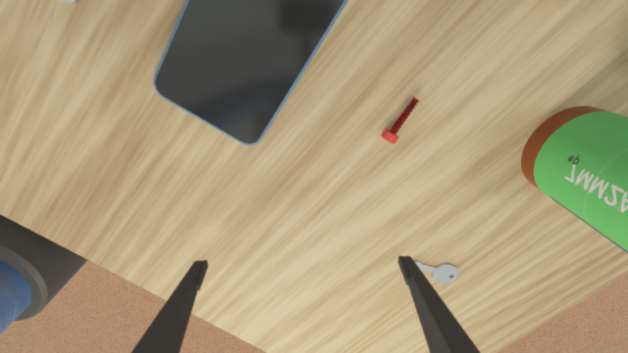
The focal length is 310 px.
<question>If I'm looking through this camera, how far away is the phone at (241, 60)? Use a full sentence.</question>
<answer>The range from the camera to the phone at (241, 60) is 18.9 cm.</answer>
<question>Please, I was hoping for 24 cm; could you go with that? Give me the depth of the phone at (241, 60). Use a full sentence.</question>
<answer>The distance from the camera to the phone at (241, 60) is 18.9 cm.</answer>
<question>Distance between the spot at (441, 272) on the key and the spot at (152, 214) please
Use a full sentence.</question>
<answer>Between the spot at (441, 272) on the key and the spot at (152, 214), the distance is 24.4 cm.</answer>
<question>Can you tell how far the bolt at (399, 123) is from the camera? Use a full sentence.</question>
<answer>The z-distance from the camera to the bolt at (399, 123) is 20.8 cm.</answer>
